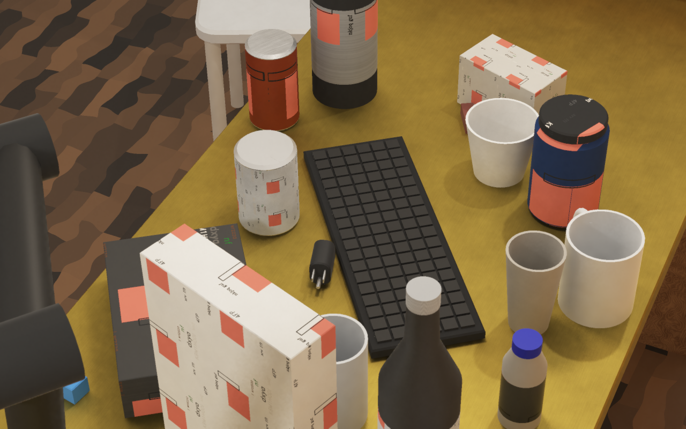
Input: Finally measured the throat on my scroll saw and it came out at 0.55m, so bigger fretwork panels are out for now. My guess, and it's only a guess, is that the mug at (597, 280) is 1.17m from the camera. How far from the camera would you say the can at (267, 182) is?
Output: 1.64m
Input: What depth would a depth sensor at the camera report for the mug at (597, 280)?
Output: 1.53m
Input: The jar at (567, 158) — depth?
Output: 1.63m
